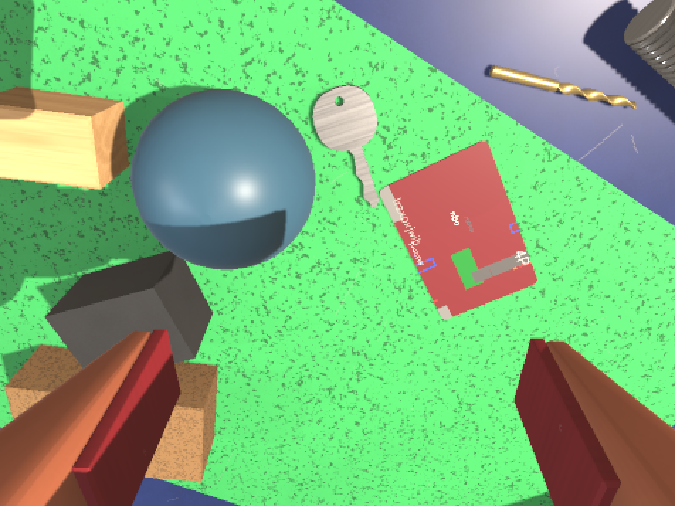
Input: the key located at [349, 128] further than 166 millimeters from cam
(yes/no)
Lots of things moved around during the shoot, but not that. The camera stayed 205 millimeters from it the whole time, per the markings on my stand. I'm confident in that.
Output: yes
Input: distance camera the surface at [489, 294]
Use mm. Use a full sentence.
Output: Along the camera's viewing axis, the surface at [489, 294] is 249 millimeters out.
